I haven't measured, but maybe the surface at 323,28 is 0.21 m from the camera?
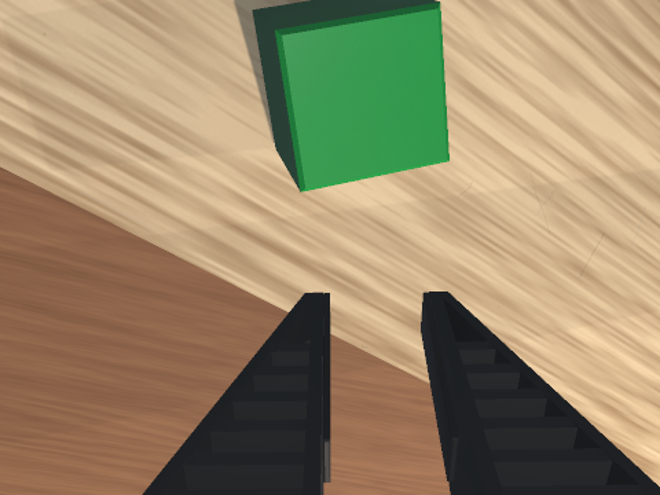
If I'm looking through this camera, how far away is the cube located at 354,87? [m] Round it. 0.18 m or so.
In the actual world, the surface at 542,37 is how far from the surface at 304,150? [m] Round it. 0.1 m
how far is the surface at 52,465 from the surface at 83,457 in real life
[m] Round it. About 0.01 m apart.
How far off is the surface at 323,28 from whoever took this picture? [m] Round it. Around 0.17 m.
